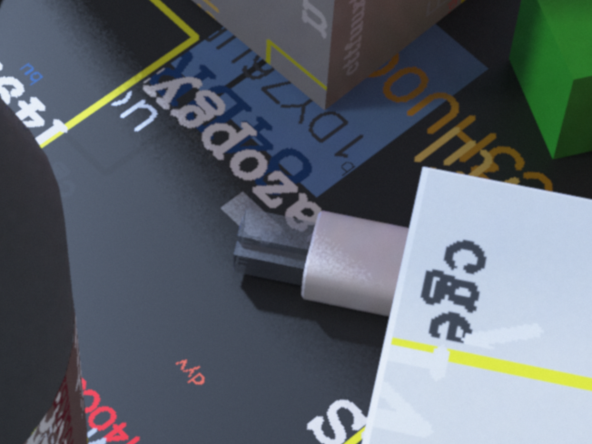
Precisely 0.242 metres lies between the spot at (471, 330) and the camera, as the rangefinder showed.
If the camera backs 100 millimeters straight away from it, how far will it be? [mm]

342 millimeters

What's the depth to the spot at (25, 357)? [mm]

approx. 257 millimeters

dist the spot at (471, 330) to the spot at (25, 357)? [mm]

approx. 58 millimeters

